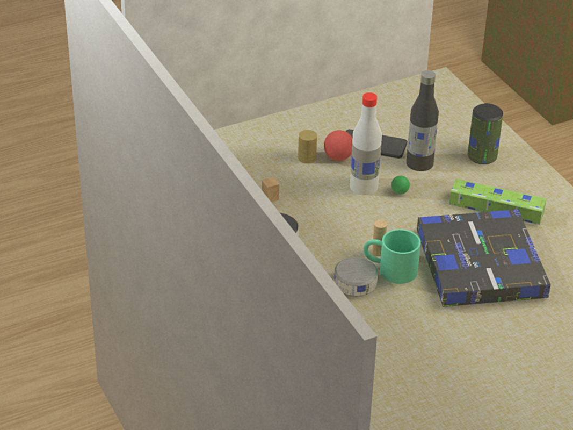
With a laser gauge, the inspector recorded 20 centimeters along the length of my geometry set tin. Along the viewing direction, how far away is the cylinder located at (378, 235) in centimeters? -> 287
